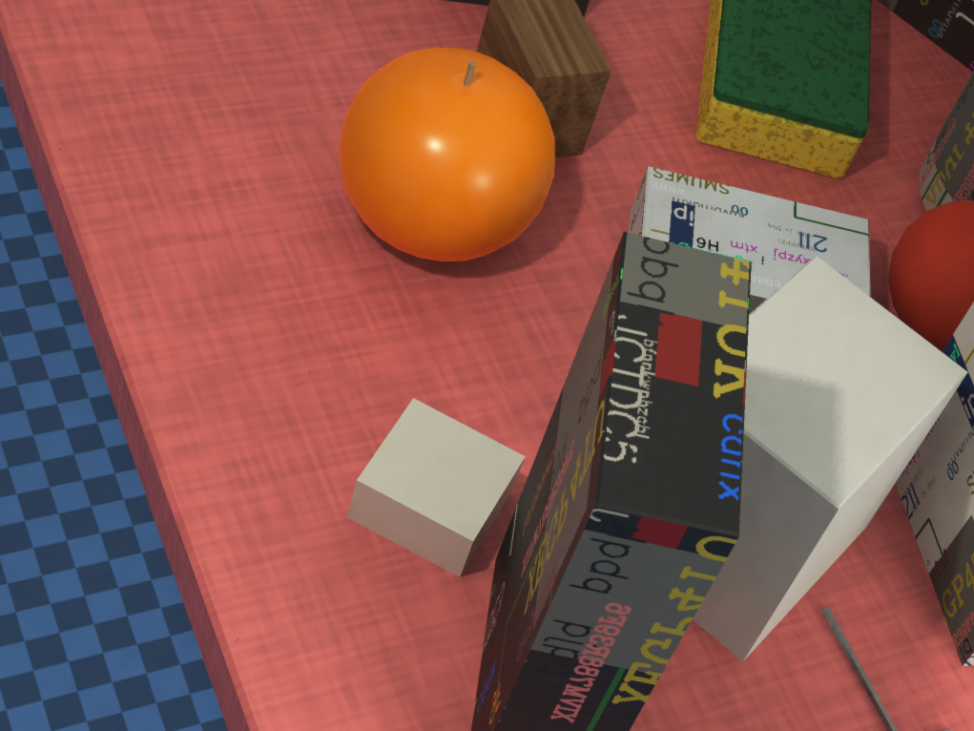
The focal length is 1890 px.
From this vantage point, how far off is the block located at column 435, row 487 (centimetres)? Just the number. 61.4
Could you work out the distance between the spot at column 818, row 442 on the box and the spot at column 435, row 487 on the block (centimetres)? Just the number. 12.9
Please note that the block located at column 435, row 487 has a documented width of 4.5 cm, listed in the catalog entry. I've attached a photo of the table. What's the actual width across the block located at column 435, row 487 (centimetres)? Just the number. 4.5
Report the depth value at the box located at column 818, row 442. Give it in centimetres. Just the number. 57.7
